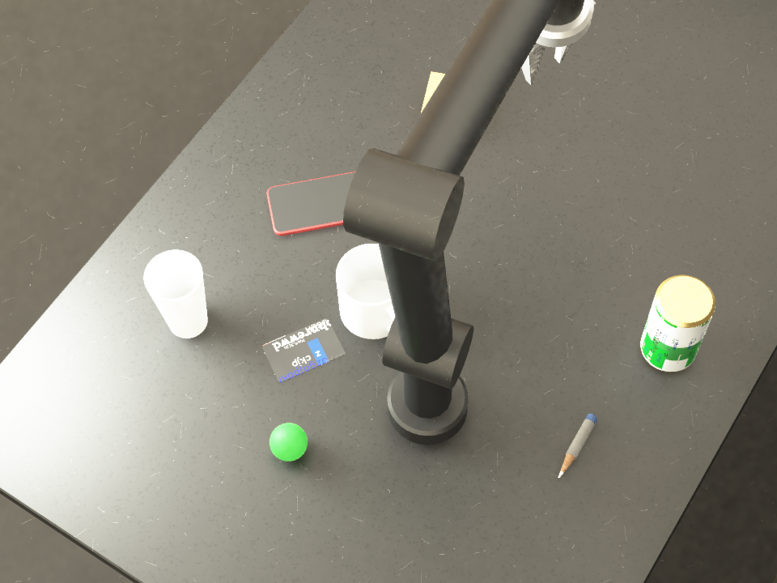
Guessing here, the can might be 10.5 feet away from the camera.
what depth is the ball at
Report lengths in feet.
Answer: Approx. 4.9 feet
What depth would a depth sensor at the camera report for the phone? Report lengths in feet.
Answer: Approx. 5.5 feet
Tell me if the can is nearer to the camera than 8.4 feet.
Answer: Yes
